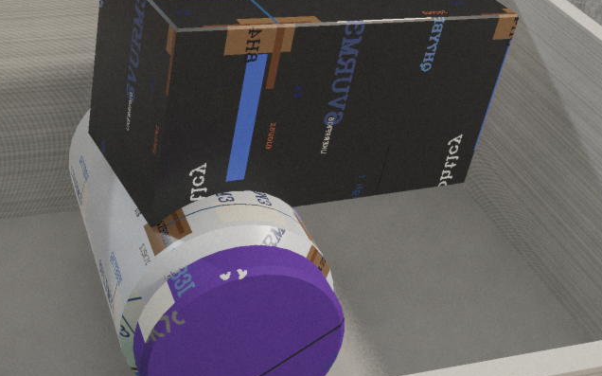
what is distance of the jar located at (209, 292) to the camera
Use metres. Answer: About 0.302 m
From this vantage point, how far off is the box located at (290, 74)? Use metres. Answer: About 0.319 m
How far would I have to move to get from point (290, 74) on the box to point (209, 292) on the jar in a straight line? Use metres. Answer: About 0.075 m
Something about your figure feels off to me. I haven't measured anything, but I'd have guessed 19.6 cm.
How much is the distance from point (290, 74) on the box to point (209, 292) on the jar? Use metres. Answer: About 0.075 m
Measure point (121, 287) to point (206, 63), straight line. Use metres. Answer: About 0.081 m
